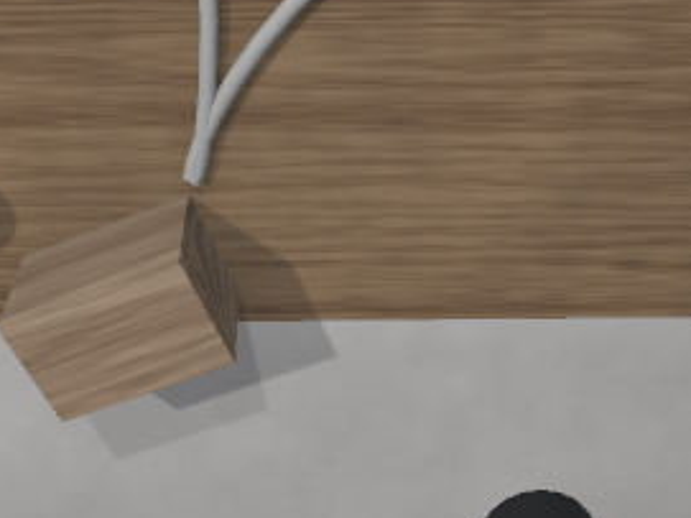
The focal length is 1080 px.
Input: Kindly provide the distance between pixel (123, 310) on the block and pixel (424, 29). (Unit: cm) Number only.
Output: 14.7
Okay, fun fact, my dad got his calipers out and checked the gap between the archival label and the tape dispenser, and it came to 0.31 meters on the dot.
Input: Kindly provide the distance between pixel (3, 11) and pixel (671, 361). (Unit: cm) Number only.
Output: 30.9
